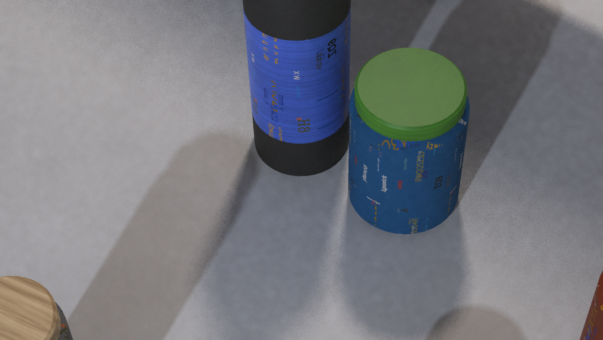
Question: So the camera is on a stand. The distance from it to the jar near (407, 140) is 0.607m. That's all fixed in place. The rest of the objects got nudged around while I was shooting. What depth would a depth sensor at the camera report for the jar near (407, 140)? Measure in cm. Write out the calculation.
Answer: Distance from the camera = 60.7 cm (from the question)
There's nothing to calculate: the depth is 60.7 cm.
